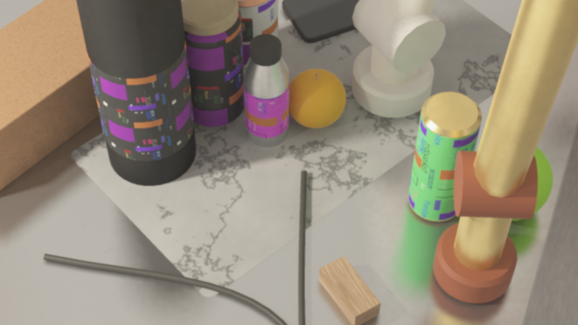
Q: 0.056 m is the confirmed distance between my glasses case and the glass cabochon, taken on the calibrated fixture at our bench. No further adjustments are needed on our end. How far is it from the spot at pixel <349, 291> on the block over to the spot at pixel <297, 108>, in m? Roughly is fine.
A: 0.21
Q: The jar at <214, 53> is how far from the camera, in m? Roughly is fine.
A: 1.01
